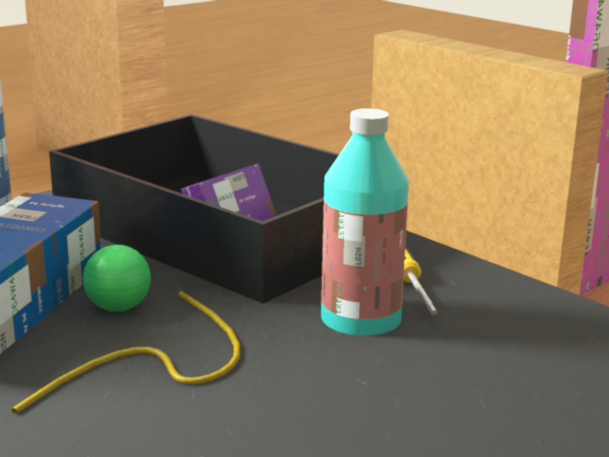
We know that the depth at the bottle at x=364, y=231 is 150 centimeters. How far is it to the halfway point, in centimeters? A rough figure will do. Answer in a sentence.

That would be 75 centimeters.

